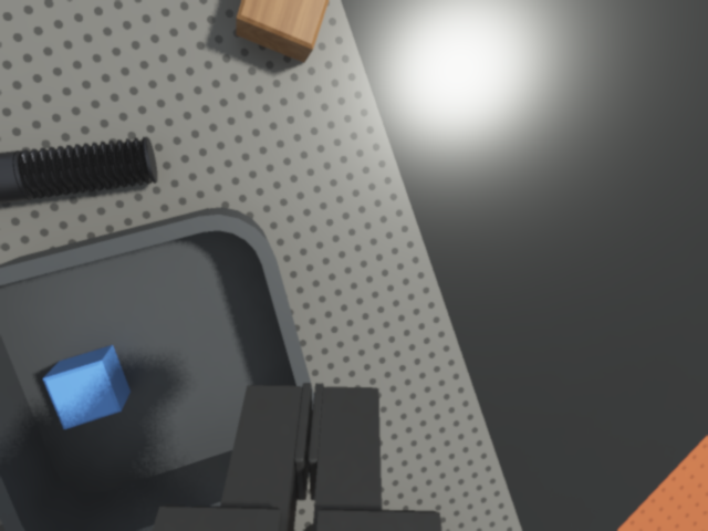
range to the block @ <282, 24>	8.4 inches
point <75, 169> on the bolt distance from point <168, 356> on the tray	3.6 inches
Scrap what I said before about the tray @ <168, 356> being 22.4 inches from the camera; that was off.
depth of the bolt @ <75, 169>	8.5 inches
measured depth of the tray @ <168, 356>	10 inches
